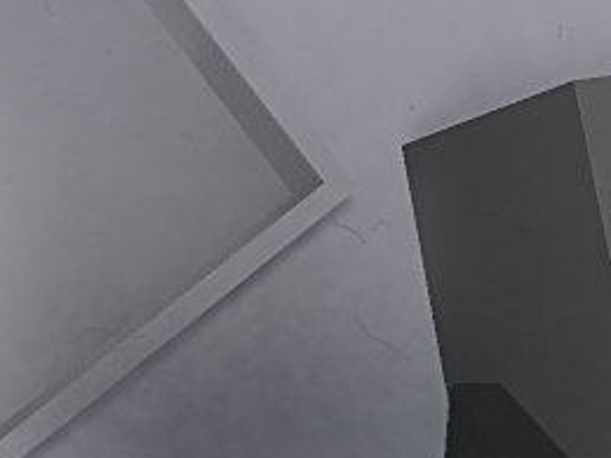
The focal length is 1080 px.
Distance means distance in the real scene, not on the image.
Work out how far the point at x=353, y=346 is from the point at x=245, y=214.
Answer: 0.038 meters
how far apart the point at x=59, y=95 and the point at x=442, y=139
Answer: 0.082 meters
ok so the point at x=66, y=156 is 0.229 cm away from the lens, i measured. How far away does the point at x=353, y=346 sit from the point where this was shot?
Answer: 0.248 meters
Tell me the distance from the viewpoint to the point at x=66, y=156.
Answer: It looks closer to 0.229 meters, so I'd double-check that 0.229 cm.
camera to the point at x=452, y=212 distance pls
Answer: 0.233 meters
